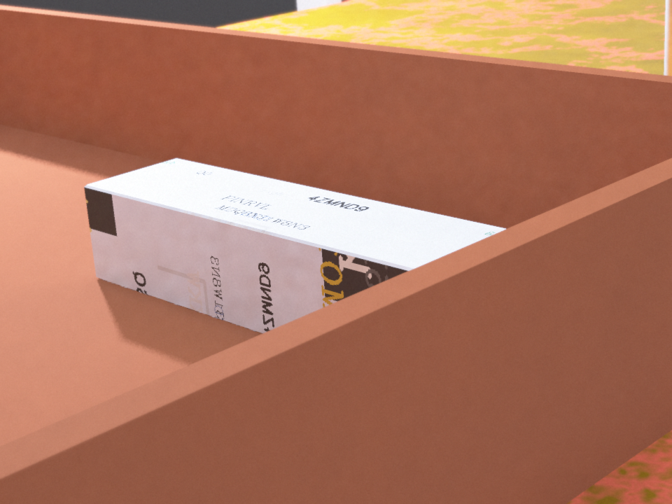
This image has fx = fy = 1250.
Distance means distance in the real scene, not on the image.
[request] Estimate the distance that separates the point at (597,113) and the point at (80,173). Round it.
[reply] Straight line: 30 cm.
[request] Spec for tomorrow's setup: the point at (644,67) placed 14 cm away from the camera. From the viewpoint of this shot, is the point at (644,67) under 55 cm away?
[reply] No
